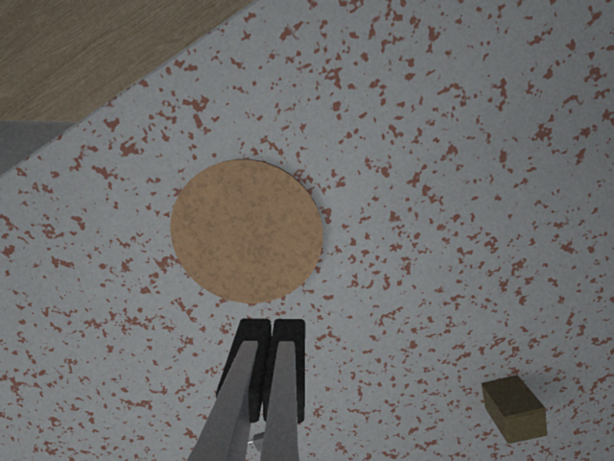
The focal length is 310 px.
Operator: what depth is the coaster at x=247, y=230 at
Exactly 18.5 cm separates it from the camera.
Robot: 18.5 cm
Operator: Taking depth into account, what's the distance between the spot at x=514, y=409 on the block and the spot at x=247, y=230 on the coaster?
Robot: 21 cm
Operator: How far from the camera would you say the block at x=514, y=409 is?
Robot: 20.2 cm
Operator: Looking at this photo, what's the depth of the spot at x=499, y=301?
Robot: 20.6 cm
